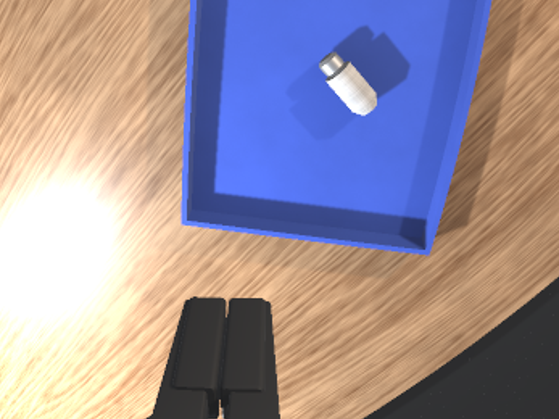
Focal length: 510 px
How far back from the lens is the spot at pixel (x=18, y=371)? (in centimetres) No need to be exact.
59
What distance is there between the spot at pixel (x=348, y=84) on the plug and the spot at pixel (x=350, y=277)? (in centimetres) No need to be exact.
20
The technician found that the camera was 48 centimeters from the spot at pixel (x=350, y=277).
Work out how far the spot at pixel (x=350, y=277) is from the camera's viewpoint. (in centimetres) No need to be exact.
48
